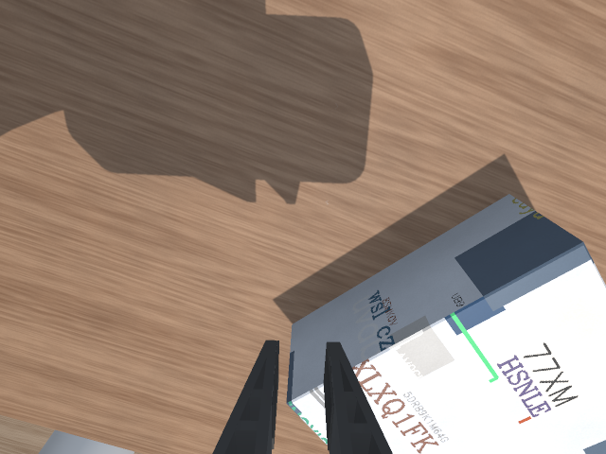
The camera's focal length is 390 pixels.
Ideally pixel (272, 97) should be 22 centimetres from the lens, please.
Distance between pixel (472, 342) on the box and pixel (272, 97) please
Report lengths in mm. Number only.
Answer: 146
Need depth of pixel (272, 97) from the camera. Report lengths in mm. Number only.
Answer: 194
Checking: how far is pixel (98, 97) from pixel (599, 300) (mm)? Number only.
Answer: 244
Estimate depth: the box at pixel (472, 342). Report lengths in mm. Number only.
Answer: 170
